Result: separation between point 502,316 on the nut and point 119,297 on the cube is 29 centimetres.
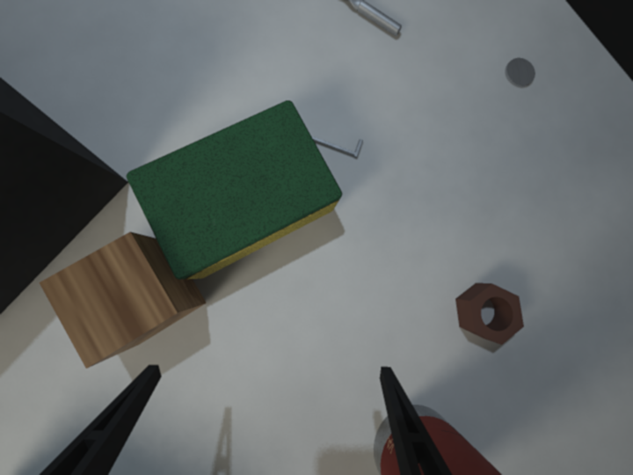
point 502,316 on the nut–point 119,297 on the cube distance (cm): 29
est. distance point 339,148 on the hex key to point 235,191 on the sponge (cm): 11
